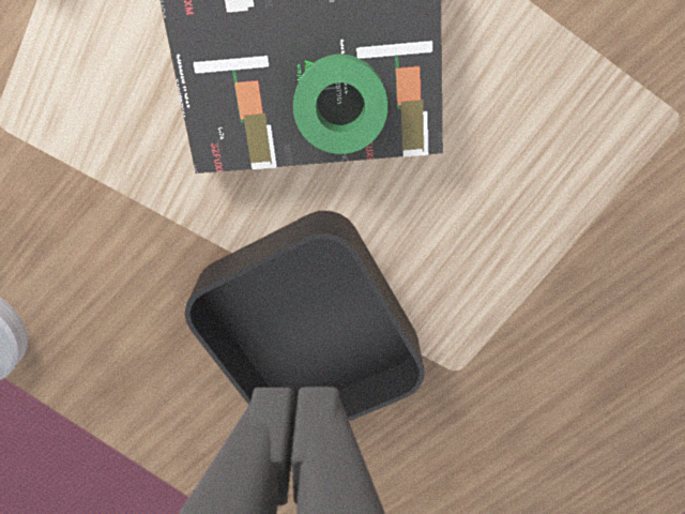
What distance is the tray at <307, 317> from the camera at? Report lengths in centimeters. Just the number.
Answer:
50
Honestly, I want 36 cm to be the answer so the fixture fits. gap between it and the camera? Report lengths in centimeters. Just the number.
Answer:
50
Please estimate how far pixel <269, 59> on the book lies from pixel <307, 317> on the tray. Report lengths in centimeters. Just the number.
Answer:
21.3
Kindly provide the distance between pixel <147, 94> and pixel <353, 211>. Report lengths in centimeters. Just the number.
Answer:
17.2
